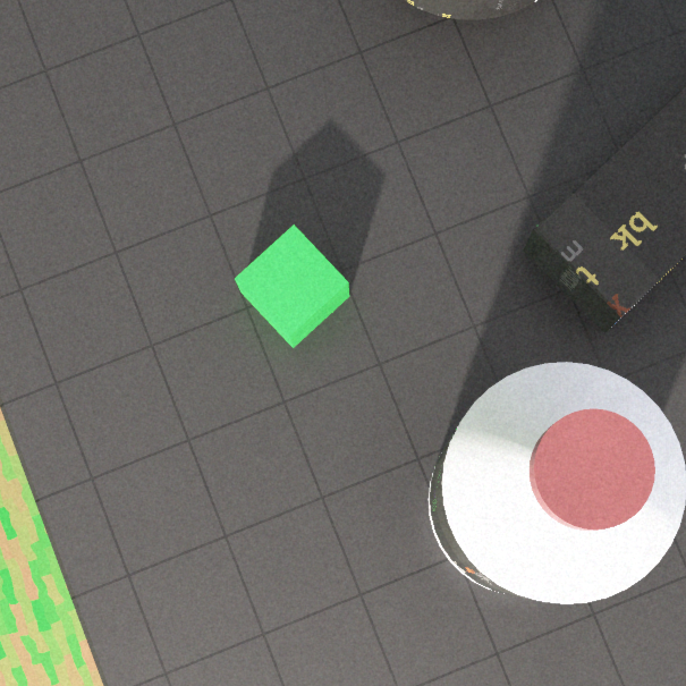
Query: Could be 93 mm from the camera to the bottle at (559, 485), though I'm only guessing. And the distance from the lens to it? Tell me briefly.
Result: Roughly 381 mm.
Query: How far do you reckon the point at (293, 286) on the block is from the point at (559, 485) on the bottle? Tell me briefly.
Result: 192 mm
